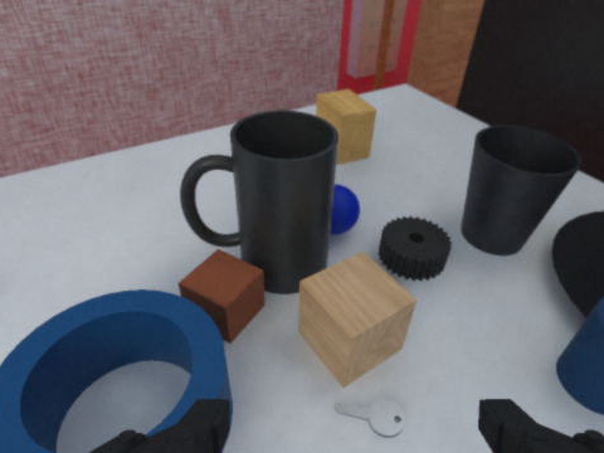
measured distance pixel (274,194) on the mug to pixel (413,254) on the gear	13 centimetres
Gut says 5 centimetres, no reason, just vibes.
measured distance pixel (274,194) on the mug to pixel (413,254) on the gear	13 centimetres
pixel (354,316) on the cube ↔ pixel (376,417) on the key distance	6 centimetres
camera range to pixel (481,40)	68 centimetres
